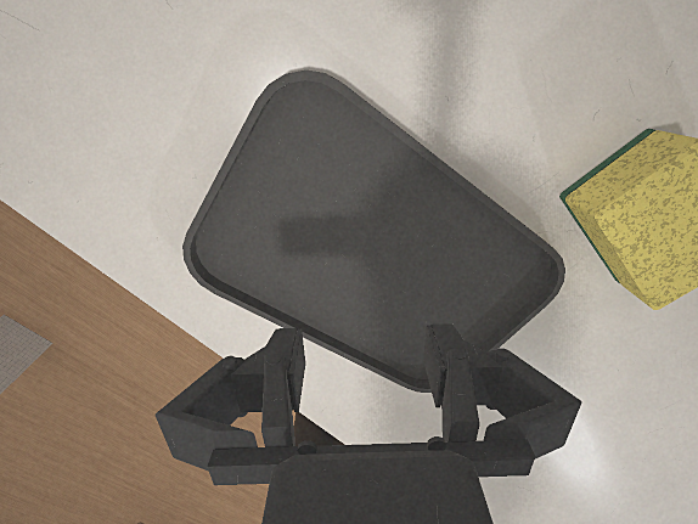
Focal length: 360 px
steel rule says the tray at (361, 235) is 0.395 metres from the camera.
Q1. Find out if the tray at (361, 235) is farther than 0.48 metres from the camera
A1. no

